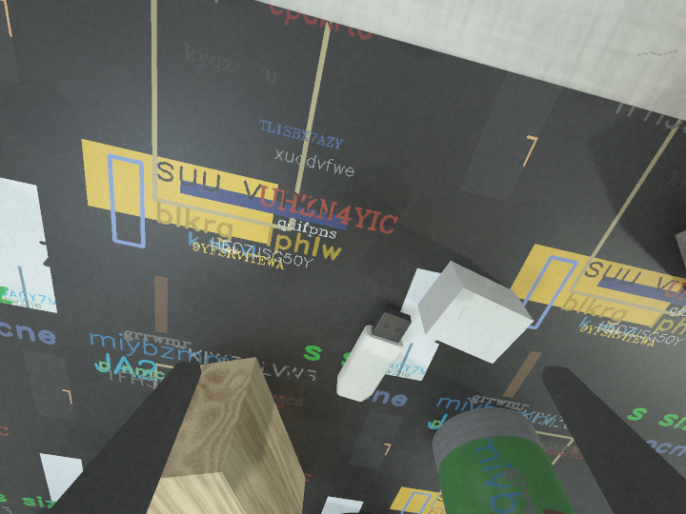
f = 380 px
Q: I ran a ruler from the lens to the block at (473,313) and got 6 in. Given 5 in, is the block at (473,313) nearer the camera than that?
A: No
